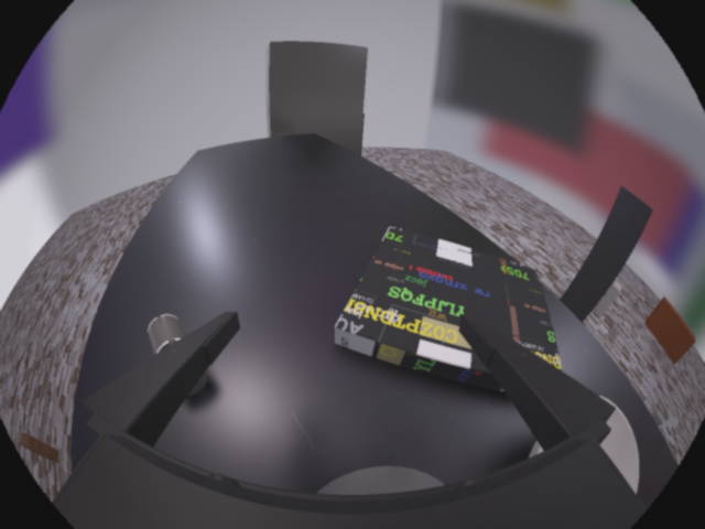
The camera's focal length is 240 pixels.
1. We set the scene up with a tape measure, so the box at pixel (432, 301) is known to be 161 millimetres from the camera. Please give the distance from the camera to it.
161 millimetres
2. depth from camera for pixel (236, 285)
Approx. 188 millimetres
